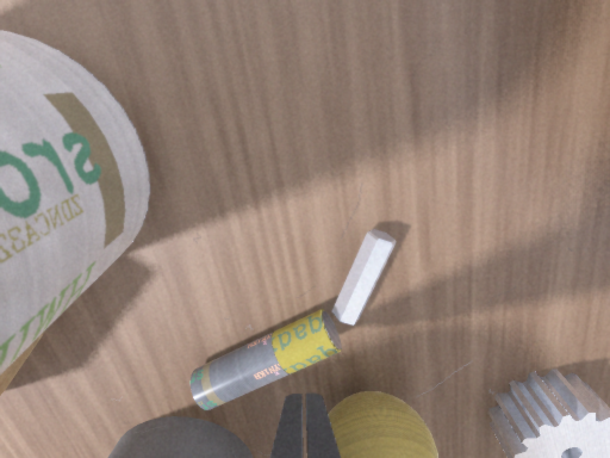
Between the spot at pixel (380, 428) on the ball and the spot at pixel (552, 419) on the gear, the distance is 60 millimeters.
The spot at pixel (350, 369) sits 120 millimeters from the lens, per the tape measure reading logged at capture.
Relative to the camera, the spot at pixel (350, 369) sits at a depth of 120 millimeters.
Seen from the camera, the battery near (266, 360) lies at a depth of 103 millimeters.
